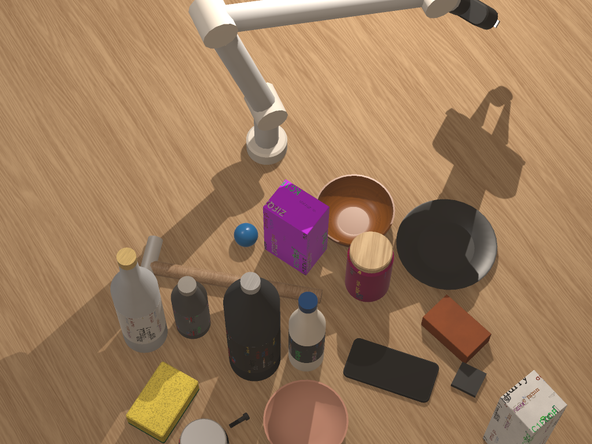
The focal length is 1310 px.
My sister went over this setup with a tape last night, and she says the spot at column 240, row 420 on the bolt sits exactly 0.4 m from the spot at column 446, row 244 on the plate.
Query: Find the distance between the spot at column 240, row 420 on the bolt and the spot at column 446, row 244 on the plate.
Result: 0.4 m
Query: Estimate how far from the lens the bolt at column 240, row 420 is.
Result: 1.78 m
